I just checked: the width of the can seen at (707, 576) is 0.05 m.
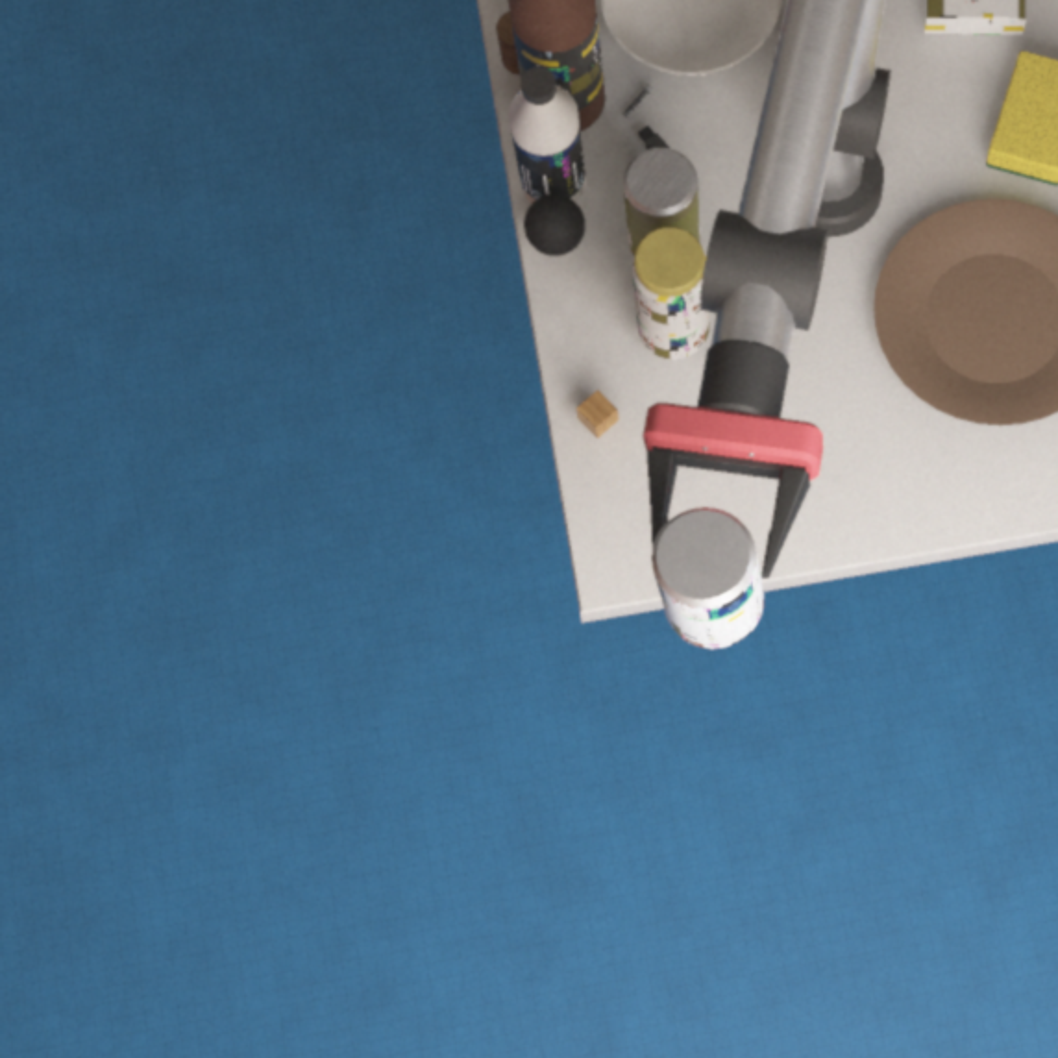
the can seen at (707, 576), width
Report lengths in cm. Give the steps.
True size = 5.0 cm (given)
So the width is 5.0 cm.
